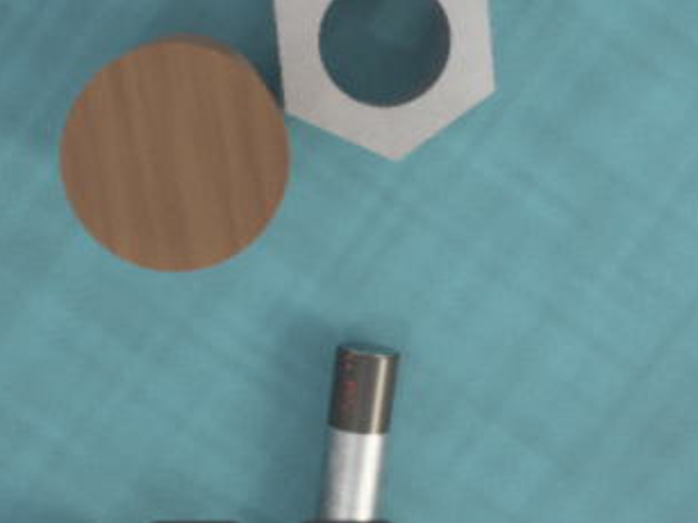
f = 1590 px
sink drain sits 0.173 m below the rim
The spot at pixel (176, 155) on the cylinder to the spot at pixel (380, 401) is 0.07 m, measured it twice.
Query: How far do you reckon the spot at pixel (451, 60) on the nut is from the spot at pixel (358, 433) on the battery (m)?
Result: 0.053 m
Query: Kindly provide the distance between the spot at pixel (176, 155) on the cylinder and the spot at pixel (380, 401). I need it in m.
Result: 0.07 m
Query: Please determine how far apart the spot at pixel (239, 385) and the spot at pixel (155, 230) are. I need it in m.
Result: 0.068 m
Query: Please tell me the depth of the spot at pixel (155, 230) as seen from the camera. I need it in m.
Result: 0.163 m
